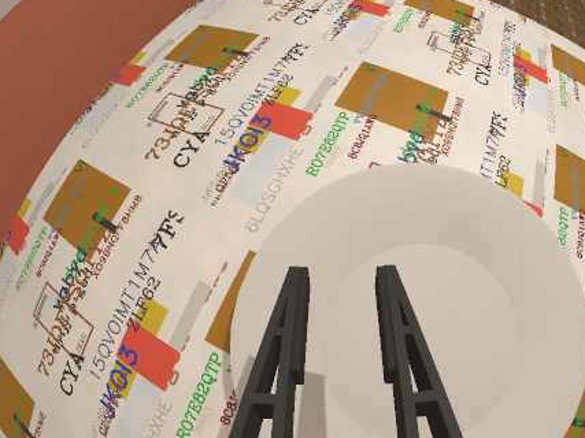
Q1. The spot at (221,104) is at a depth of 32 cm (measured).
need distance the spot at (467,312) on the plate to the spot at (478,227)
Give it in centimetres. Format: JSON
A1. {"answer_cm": 6.9}

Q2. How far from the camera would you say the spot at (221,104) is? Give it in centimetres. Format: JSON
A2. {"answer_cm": 32}

